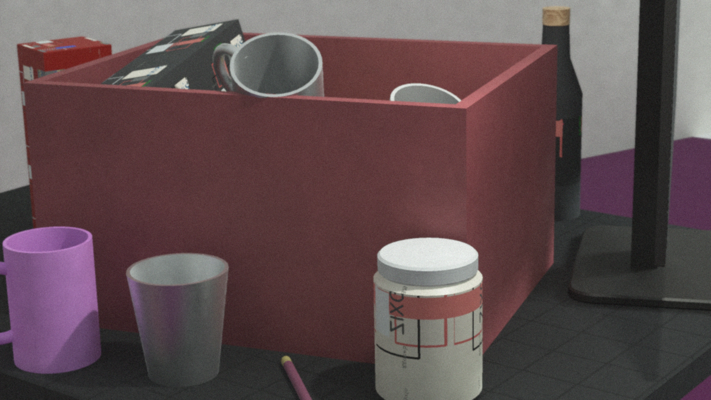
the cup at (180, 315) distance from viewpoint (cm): 106.7
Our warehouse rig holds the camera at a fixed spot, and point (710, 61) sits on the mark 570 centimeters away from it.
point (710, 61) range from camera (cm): 570
